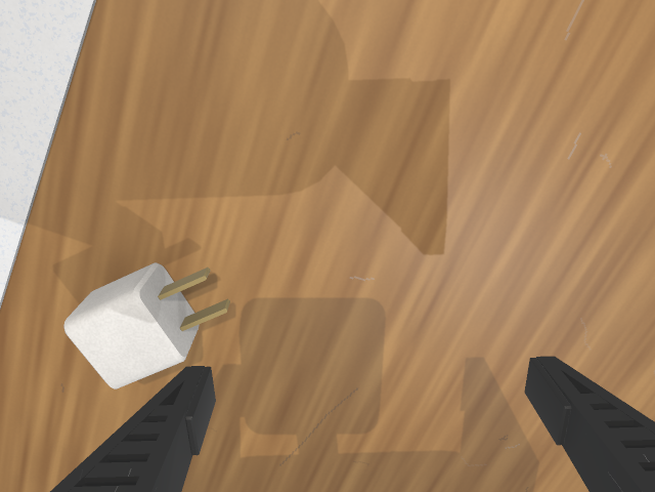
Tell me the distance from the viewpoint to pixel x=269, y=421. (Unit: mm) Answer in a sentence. It's 183 mm away.
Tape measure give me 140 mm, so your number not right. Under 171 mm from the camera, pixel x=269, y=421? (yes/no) yes
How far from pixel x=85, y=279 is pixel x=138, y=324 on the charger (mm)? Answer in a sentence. It comes to 27 mm.
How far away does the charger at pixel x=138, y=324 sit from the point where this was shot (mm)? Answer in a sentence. The depth is 104 mm.
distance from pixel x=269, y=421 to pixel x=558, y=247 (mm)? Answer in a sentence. It comes to 96 mm.
